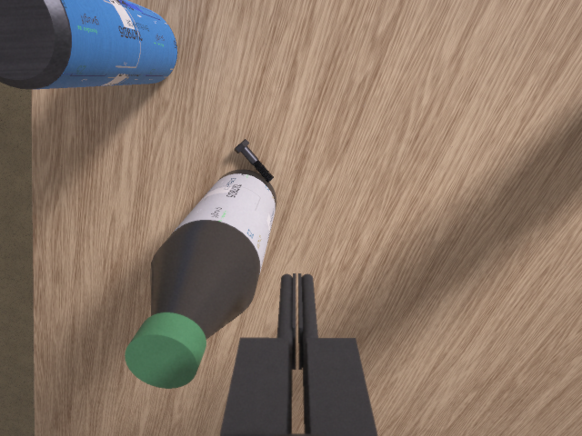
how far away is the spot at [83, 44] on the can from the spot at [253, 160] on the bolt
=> about 0.149 m
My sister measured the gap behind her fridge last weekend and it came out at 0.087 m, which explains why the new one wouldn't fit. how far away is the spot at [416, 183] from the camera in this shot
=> about 0.293 m
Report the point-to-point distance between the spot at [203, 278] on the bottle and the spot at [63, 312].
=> about 0.317 m
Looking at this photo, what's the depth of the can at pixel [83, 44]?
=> about 0.15 m
